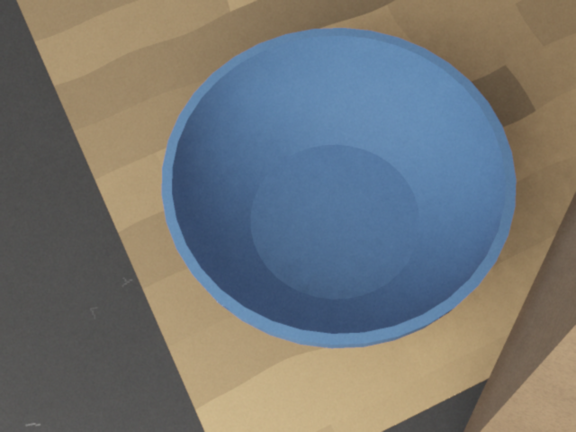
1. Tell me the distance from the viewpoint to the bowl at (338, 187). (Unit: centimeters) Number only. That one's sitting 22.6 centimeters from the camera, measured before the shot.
22.6
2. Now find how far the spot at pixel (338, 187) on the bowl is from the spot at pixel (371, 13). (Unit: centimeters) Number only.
5.7
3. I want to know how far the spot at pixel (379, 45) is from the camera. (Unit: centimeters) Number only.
21.6
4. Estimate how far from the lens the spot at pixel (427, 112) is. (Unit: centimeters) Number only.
22.1
